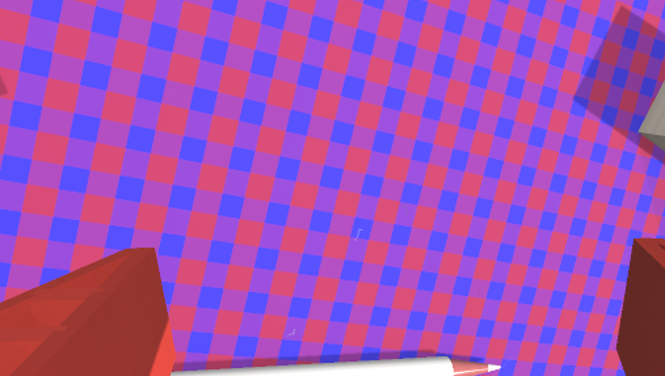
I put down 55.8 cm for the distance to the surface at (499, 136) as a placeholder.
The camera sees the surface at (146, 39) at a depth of 13.8 cm.
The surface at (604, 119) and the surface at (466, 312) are 6.4 cm apart.
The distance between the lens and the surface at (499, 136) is 16.8 cm.
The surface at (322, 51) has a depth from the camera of 15 cm.
